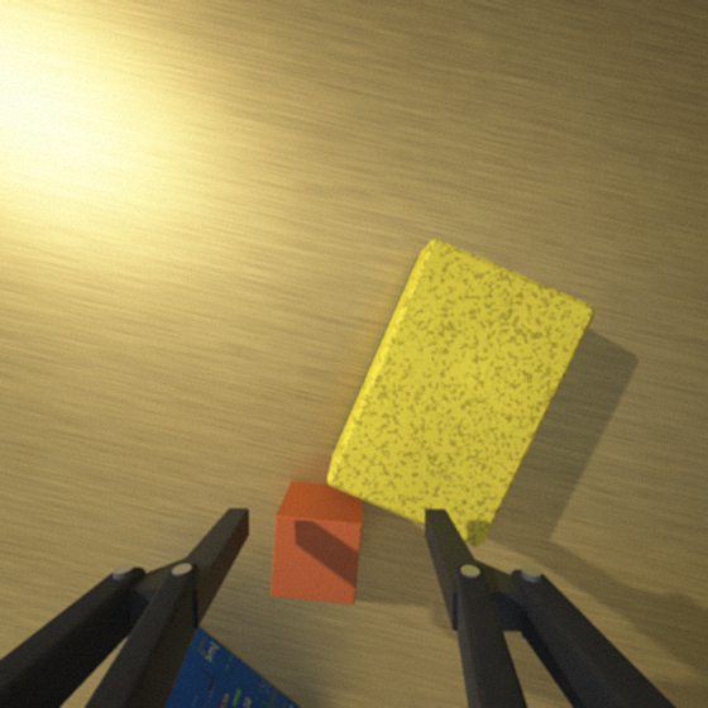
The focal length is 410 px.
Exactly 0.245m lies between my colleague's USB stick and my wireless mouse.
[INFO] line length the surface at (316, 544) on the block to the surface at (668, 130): 0.234m.
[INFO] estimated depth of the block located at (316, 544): 0.166m.
